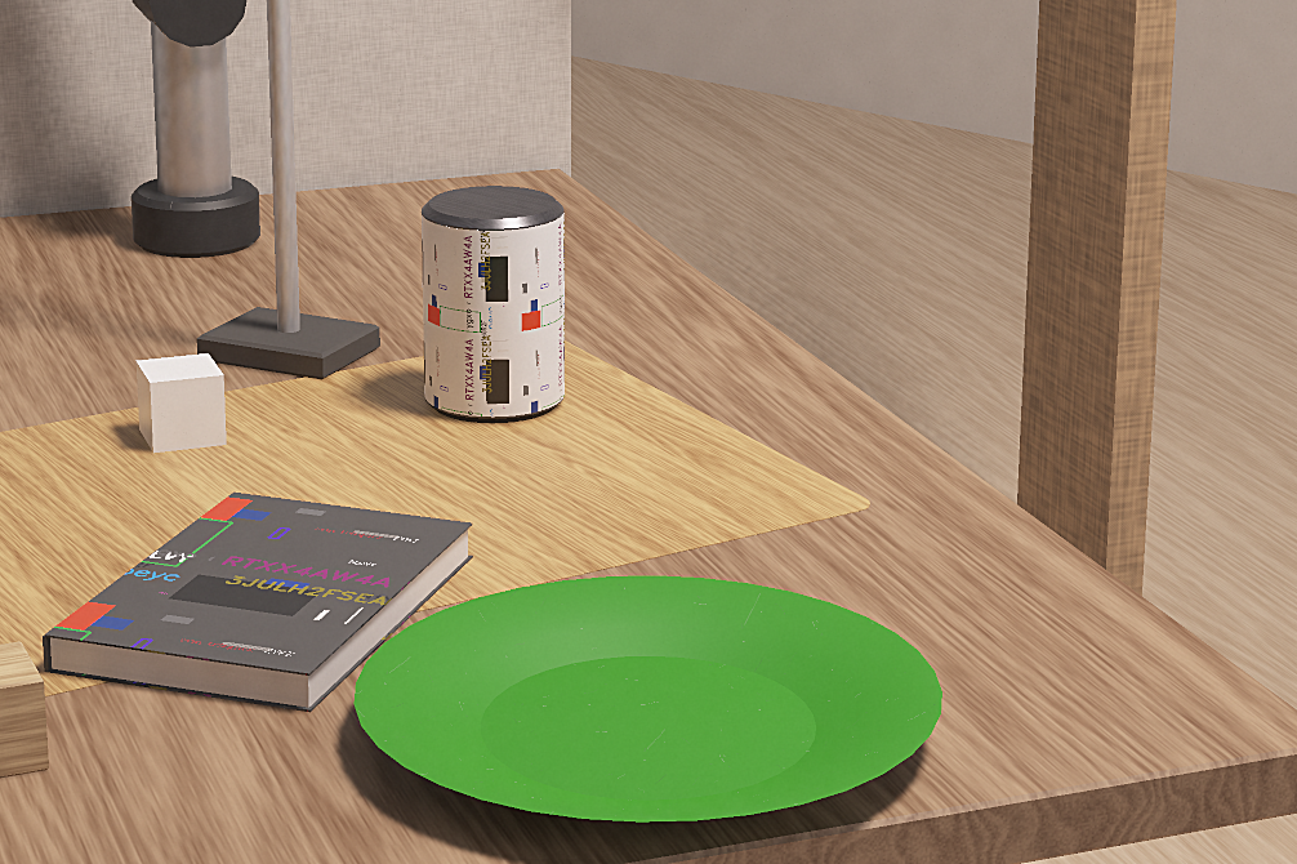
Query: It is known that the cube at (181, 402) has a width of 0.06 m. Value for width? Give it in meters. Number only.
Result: 0.06
